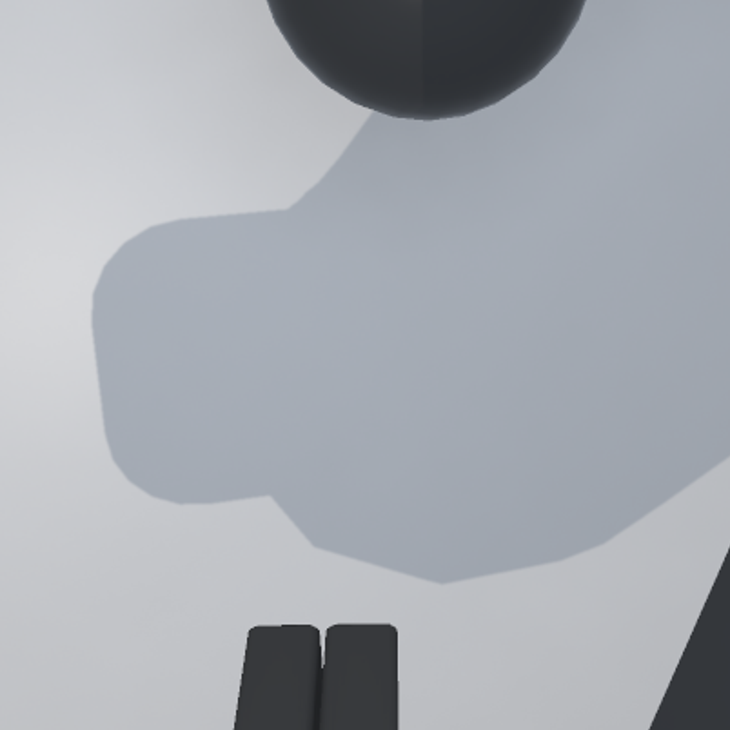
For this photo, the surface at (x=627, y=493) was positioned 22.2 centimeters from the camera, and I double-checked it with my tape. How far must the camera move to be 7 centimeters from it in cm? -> 15.2 centimeters.
